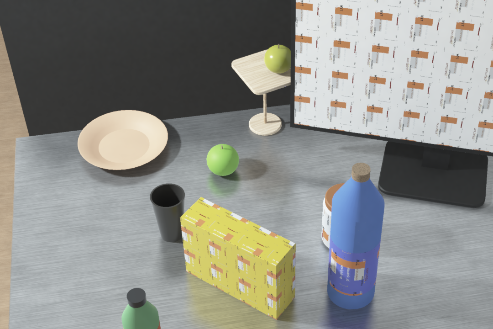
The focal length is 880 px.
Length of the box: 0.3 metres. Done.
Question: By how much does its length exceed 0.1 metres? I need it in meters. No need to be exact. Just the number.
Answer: 0.2

